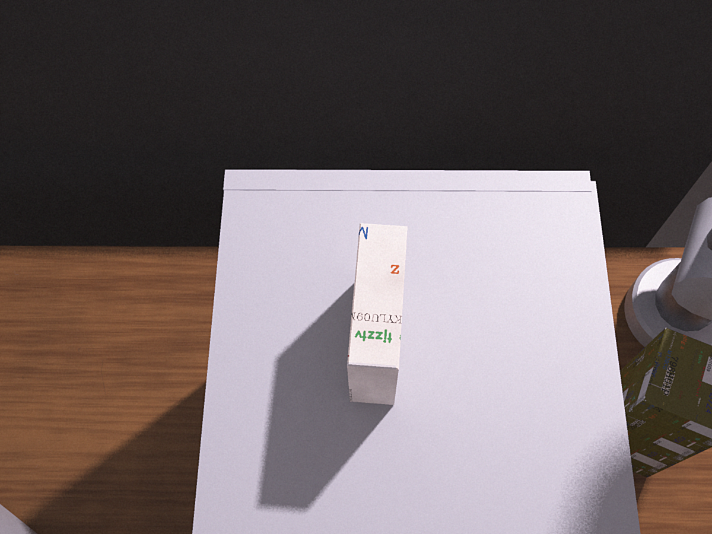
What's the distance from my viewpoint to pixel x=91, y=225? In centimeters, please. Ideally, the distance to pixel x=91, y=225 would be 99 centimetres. Around 110.5 centimetres.
